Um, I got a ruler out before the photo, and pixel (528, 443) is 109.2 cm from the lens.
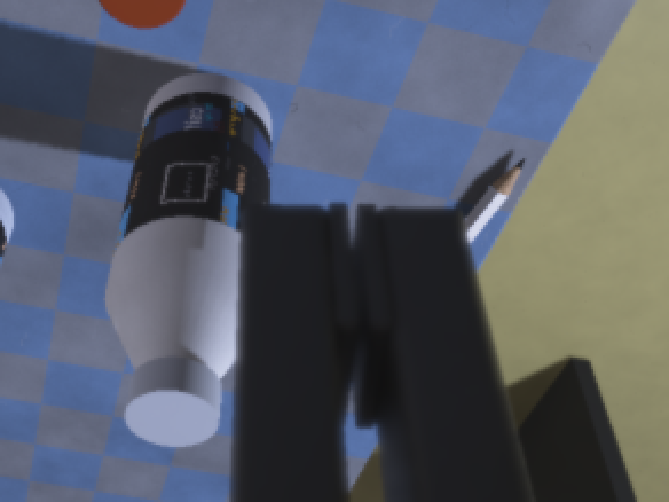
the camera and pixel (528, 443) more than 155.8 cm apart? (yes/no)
No.
